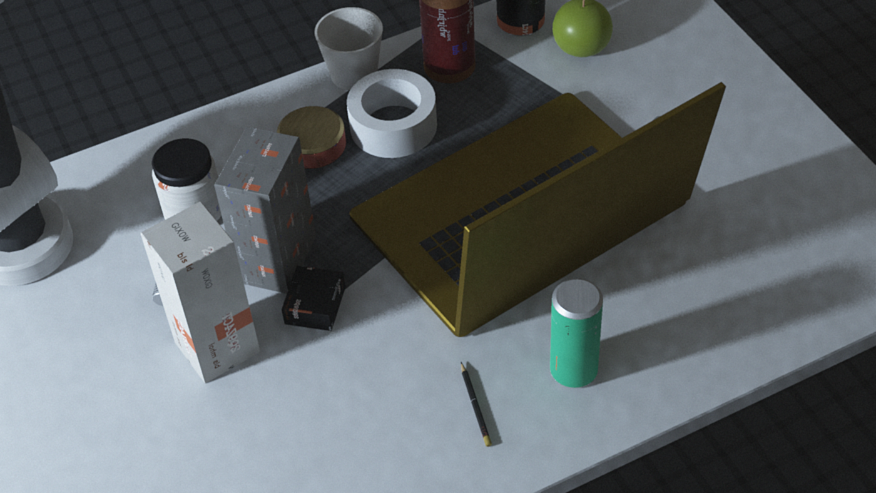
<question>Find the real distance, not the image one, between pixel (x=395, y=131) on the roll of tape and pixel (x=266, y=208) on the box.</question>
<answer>0.27 m.</answer>
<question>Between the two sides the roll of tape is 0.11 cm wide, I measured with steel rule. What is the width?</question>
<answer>About 0.11 m, going by the photo. Is 0.11 cm a typo?</answer>
